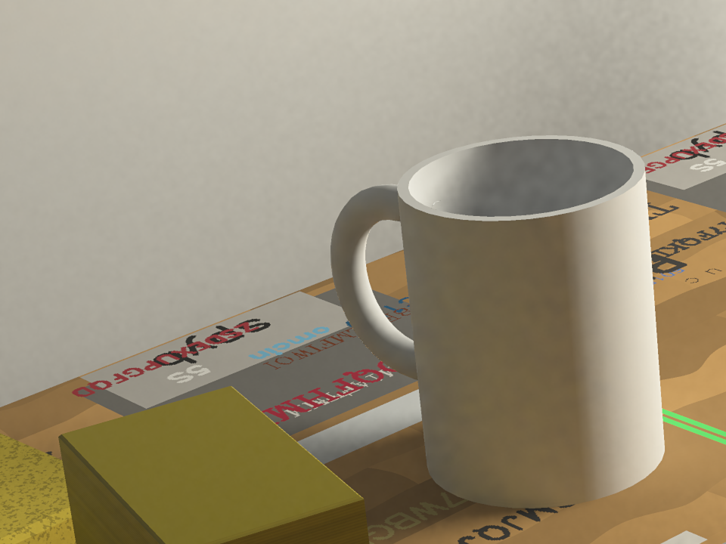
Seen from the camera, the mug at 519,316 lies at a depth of 0.65 m.
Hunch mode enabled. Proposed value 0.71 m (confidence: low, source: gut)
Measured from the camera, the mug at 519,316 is 0.65 m away.
